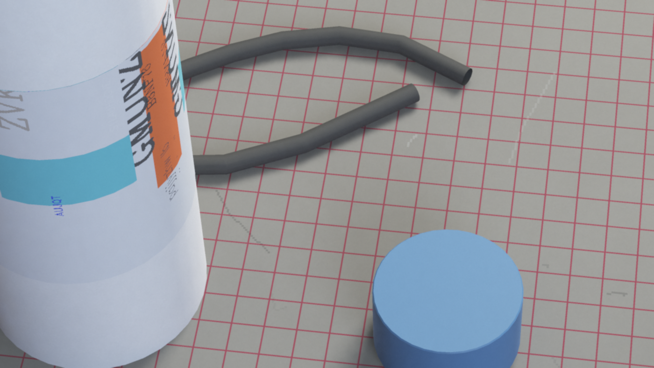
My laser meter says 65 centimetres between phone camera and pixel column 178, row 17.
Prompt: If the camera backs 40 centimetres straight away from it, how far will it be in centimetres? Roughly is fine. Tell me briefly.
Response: That would be 105 centimetres.

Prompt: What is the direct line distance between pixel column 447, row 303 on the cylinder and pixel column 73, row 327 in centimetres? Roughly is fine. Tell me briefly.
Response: Straight line: 10 centimetres.

